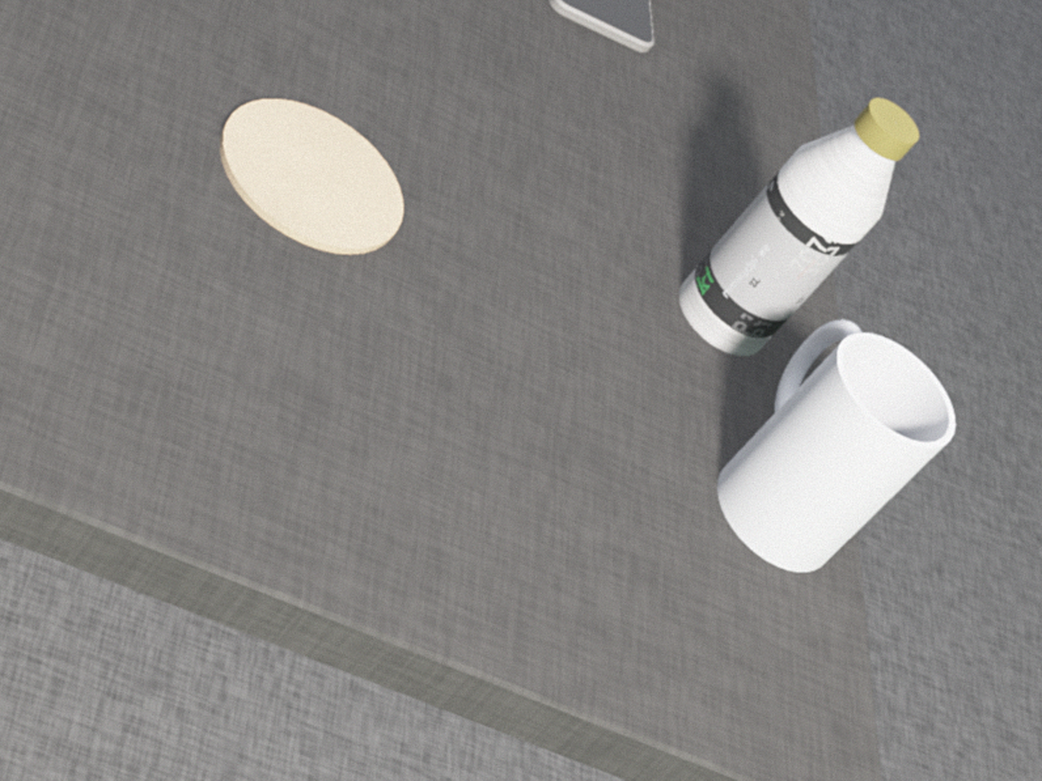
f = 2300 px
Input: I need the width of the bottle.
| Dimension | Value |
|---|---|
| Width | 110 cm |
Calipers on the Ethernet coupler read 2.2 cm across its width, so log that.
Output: Roughly 5.3 cm. The 110 cm figure must have the wrong number or unit.
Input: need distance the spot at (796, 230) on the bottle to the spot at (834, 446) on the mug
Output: 13.5 cm.
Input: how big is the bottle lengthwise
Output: 15.9 cm.
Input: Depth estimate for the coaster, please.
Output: 109.7 cm.
